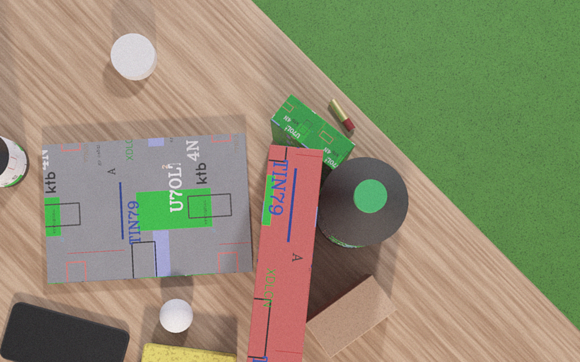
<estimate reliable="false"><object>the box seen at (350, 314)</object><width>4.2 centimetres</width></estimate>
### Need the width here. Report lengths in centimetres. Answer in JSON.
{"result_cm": 5.4}

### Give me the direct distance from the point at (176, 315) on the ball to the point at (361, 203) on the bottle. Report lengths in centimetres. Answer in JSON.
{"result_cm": 35.6}

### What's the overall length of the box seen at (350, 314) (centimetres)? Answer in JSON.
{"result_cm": 9.3}

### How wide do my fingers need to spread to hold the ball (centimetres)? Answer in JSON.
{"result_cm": 3.9}

